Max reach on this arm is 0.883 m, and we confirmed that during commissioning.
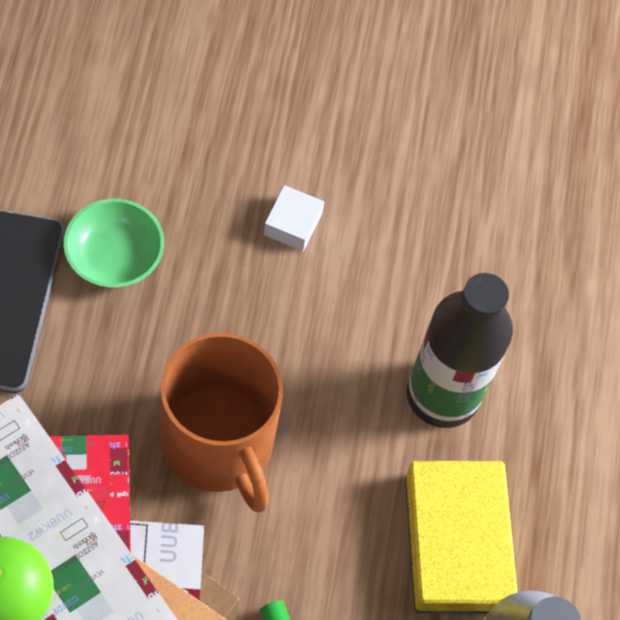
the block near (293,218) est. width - 0.037 m
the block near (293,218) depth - 1.264 m
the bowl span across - 0.079 m
